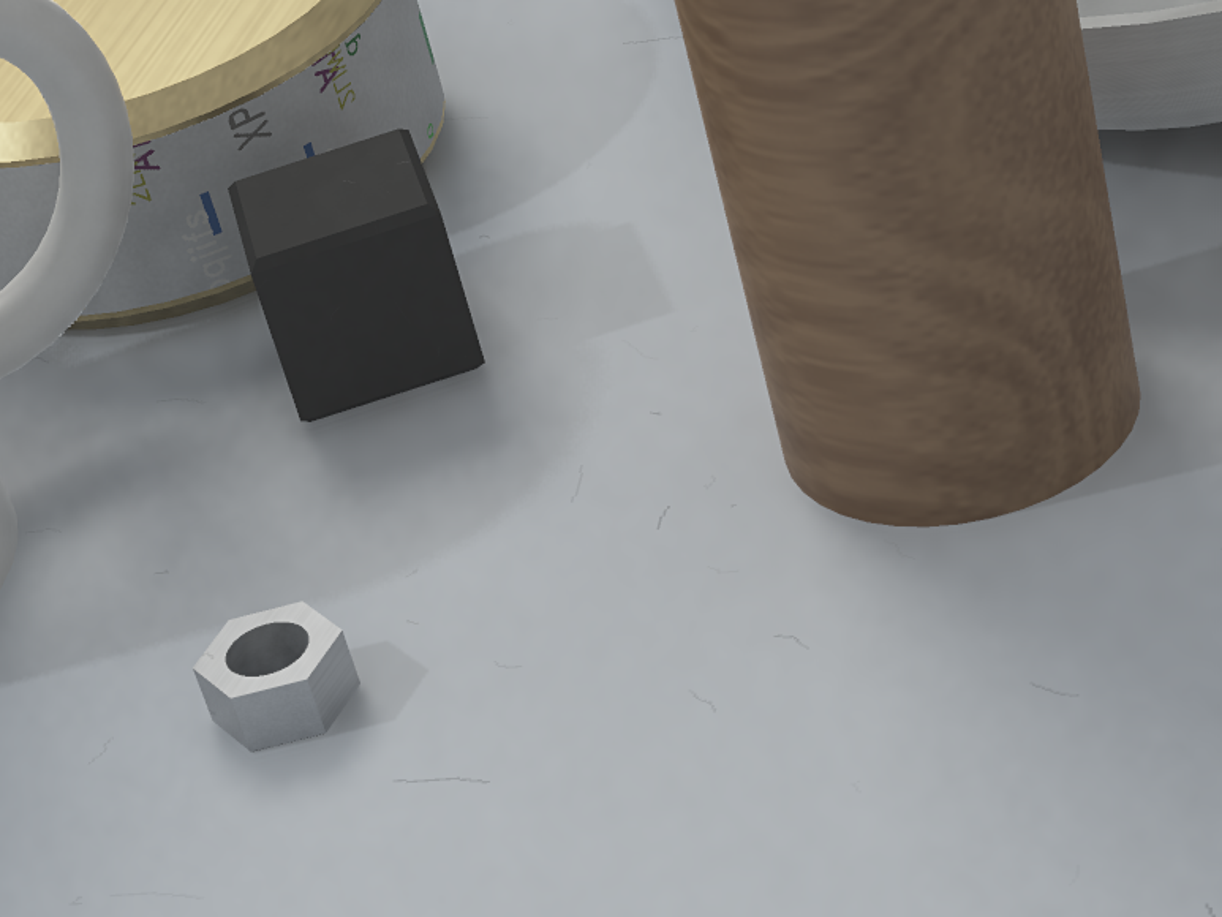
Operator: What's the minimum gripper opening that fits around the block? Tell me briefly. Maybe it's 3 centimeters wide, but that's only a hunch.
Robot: Approximately 2.6 centimeters.
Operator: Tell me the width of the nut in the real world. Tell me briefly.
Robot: Something like 1.8 centimeters.
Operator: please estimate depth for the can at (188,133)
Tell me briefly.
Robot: 46.3 centimeters.
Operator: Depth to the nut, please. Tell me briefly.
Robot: Depth: 38.9 centimeters.
